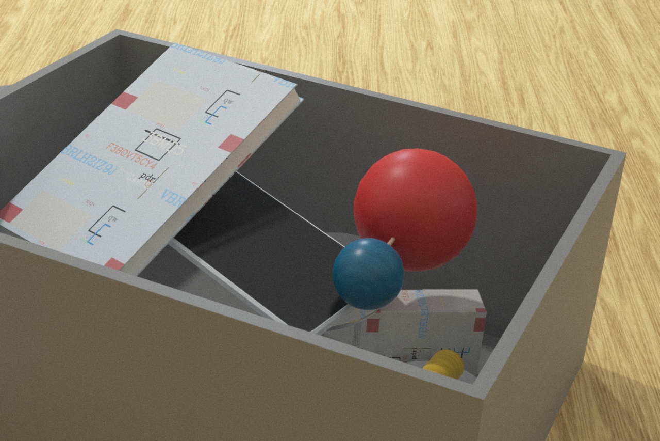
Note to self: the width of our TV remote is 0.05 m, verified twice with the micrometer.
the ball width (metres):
0.04
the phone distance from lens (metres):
0.75
